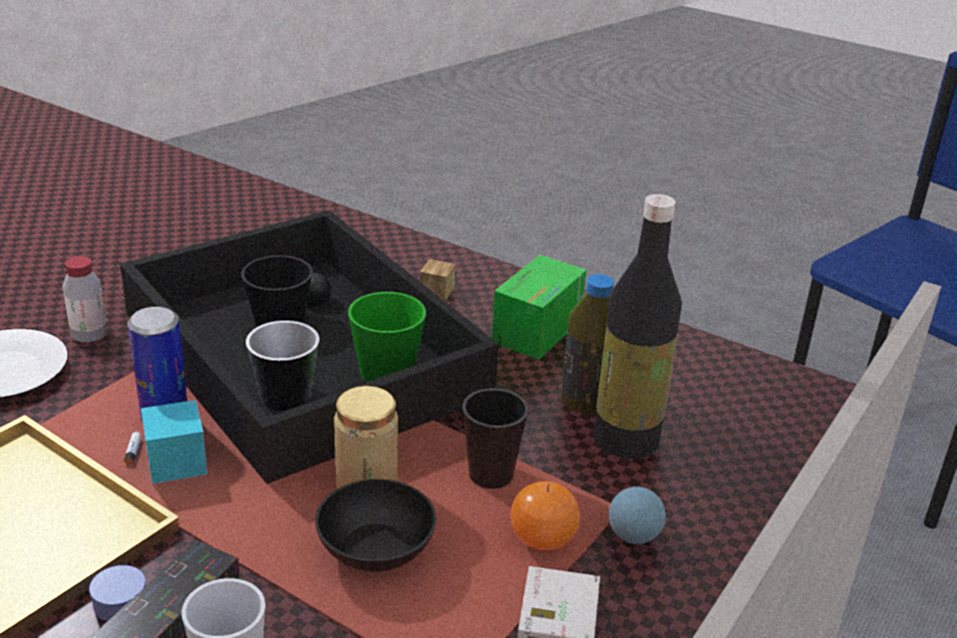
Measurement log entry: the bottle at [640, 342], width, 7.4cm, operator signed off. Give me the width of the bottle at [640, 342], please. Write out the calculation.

Real size = 7.4 cm (as stated)
There's nothing to calculate: the width is 7.4 cm.
